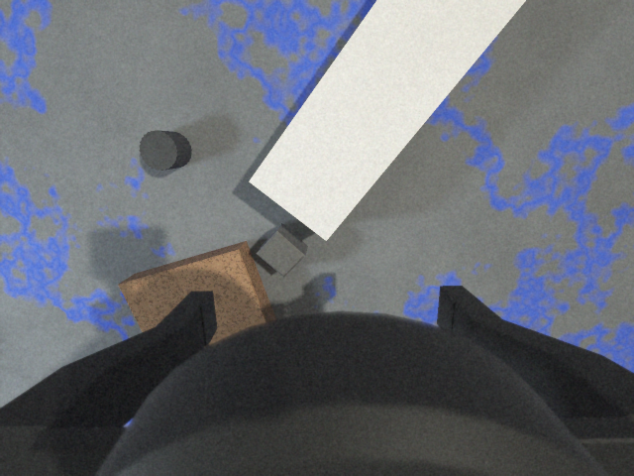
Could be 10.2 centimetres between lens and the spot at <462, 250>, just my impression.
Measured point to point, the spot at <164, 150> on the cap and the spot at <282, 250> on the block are 9.4 centimetres apart.
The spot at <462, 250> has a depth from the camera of 22.9 centimetres.
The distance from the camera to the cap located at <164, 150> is 19.9 centimetres.
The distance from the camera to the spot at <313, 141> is 17.9 centimetres.
